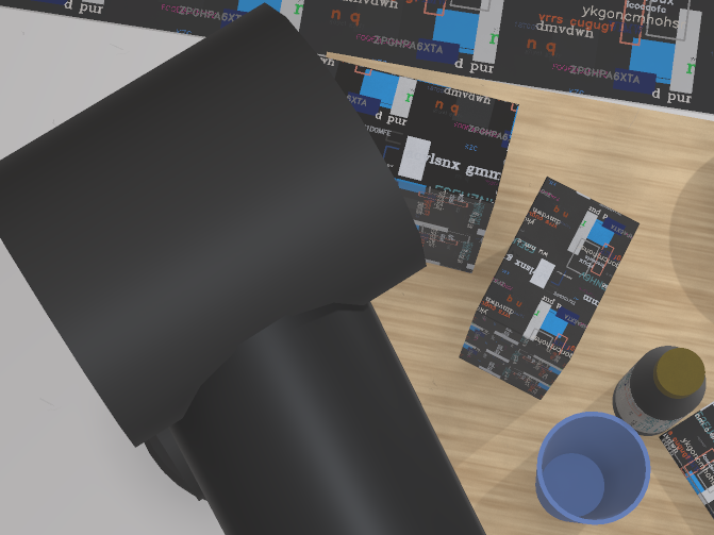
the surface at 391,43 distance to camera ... 84.2 inches
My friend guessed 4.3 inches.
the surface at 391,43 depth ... 84.2 inches
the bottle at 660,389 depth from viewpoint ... 43.3 inches
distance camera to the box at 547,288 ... 42 inches
